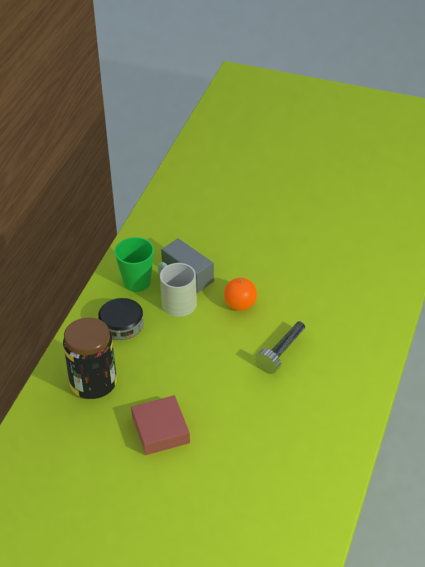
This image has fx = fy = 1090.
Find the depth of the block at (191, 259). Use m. 2.14 metres
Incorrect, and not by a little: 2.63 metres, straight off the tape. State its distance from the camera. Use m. 2.63 metres
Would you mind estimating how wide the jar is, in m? 0.1 metres
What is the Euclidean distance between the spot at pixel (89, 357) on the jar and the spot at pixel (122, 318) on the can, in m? 0.24 metres
